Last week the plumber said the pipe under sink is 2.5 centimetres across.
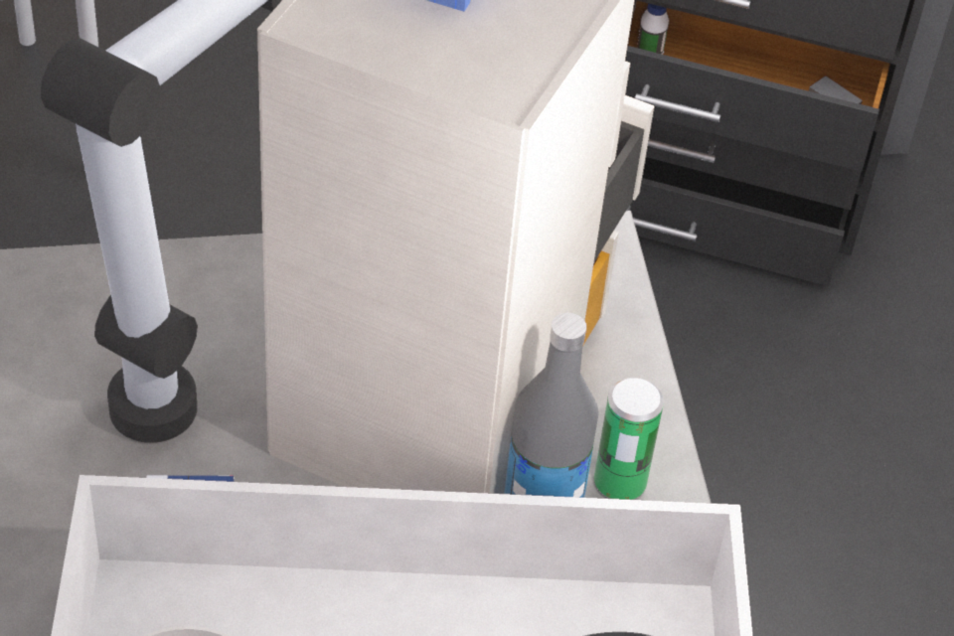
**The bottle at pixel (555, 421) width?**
Probably around 7 centimetres.

